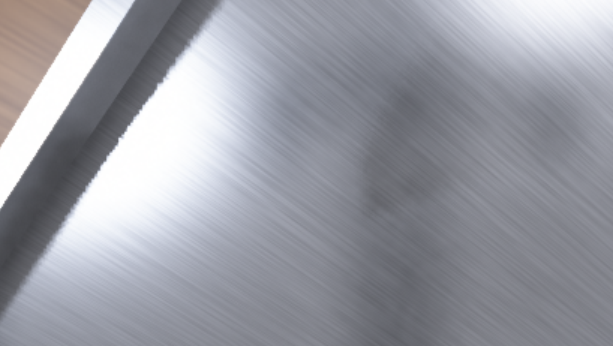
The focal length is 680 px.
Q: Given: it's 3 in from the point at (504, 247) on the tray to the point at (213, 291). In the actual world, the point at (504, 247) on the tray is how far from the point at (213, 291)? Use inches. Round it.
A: 3
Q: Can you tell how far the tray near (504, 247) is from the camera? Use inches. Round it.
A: 7
